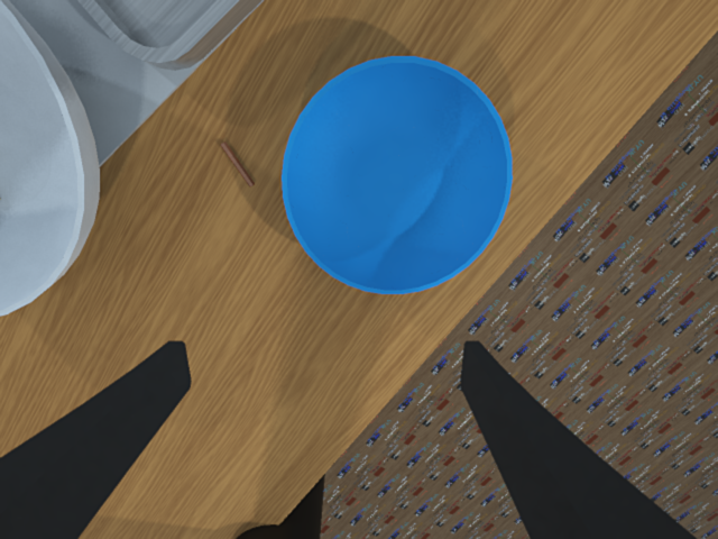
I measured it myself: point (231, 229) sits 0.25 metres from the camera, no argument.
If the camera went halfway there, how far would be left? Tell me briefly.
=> That comes to 0.125 metres.
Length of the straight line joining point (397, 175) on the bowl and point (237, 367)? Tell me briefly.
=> Straight line: 0.21 metres.
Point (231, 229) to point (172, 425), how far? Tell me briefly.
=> Straight line: 0.2 metres.
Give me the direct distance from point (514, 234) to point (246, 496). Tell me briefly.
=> It comes to 0.362 metres.
